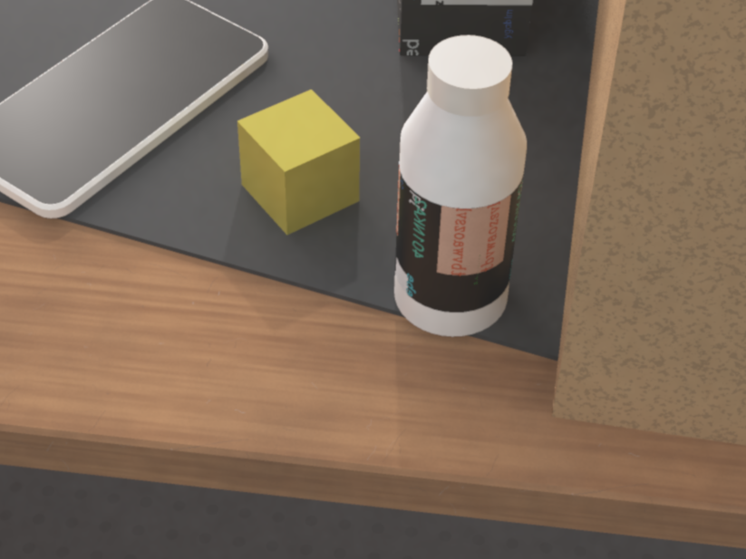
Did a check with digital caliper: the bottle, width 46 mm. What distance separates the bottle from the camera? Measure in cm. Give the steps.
Actual span = 4.6 cm (as stated)
Opposite edges: (399, 181), (520, 190)
Span in pixels = sqrt((520 - 399)**2 + (190 - 181)**2) = 121 px
Focal length ~ 1440 px
Depth = focal length * actual span / span in pixels = 1440 * 4.6 / 121 = 54.7 cm
